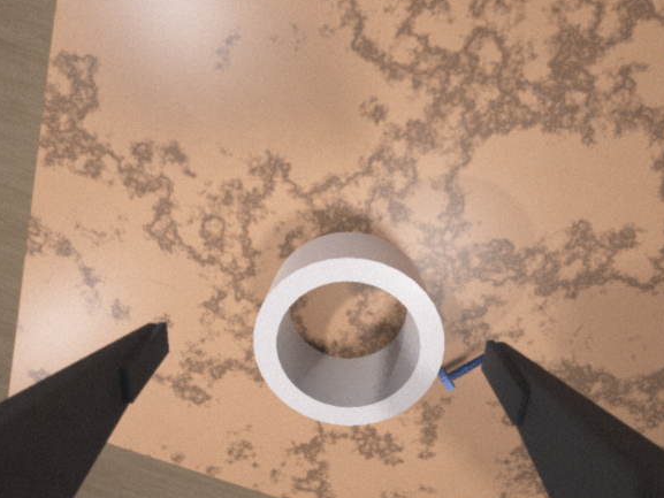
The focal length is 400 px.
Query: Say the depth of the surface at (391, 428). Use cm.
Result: That's 28.3 centimetres.
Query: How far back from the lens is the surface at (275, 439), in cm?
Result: 29.1 centimetres from the camera.
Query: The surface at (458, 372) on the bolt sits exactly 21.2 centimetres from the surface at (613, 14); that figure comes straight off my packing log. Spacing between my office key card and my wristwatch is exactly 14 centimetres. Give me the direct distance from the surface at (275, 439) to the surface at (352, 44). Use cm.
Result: Straight line: 26.5 centimetres.
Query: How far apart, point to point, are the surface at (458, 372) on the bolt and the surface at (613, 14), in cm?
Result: I get 21.2 centimetres.
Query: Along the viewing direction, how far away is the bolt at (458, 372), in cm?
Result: It's 25.7 centimetres away.
